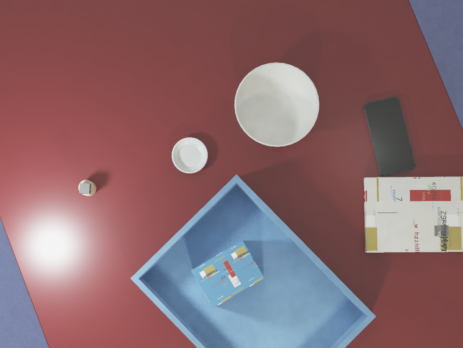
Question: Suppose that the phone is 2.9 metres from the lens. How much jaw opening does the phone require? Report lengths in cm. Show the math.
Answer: Depth = 290.0 cm (as stated)
Endpoints: (371, 140), (407, 132)
Size in the image = sqrt((407 - 371)^2 + (140 - 132)^2) = 37 px
Focal length ≈ 980 px
Actual size = depth * size in the image / focal length = 290.0 * 37 / 980 = 10.9 cm
